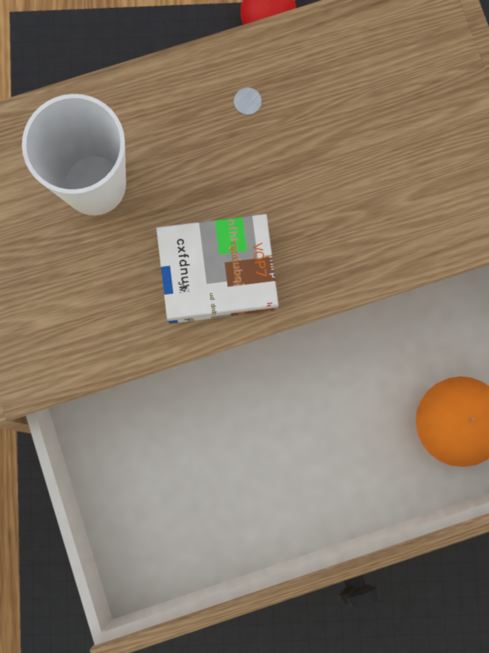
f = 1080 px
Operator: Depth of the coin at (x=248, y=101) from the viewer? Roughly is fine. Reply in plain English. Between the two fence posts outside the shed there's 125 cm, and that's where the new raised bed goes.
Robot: Measured from the camera, the coin at (x=248, y=101) is 88 cm away.
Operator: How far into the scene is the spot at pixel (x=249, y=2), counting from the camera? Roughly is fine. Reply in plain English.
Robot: The depth of the spot at pixel (x=249, y=2) is 144 cm.
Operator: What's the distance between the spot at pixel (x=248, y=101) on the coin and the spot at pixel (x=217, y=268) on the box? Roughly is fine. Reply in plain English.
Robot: The vector from the spot at pixel (x=248, y=101) on the coin to the spot at pixel (x=217, y=268) on the box has a length of 15 cm.
